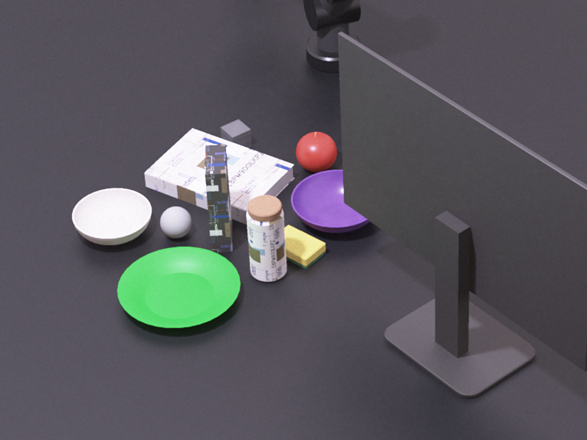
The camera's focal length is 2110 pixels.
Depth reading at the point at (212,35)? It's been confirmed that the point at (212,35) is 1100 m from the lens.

I think there's been a mix-up: it looks like 4.3 m, not 1100 m.

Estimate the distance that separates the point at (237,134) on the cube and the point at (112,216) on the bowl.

Looks like 0.3 m.

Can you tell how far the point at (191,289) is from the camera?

3.69 m.

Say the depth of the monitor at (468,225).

The camera is 3.36 m from the monitor at (468,225).

